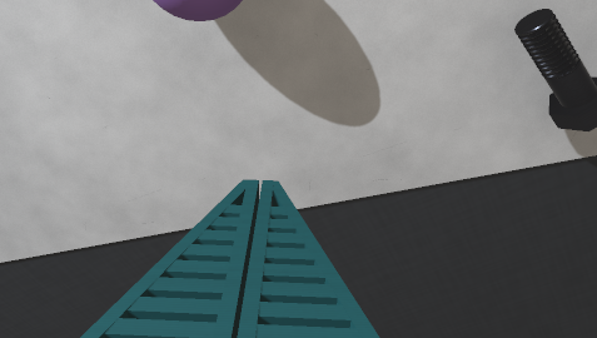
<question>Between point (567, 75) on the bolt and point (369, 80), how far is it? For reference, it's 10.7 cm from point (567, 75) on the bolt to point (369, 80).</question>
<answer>10.7 cm</answer>
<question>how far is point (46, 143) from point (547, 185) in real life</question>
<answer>35.3 cm</answer>
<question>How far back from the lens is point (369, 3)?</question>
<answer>22.9 cm</answer>
